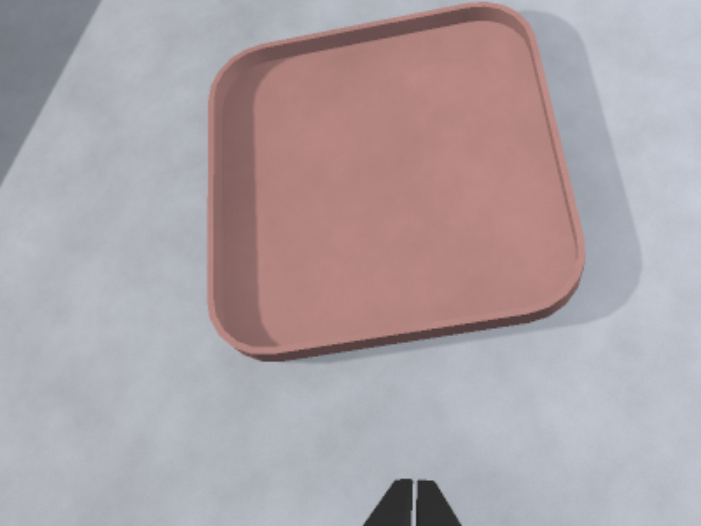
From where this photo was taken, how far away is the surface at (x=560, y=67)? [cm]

~47.4 cm

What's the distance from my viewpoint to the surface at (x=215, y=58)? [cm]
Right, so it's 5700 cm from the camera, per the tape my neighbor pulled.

Roughly 54.1 cm. The 5700 cm figure must have the wrong number or unit.

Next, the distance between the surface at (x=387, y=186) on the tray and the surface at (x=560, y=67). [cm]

~14.1 cm

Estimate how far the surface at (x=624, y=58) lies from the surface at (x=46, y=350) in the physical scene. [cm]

~41.5 cm

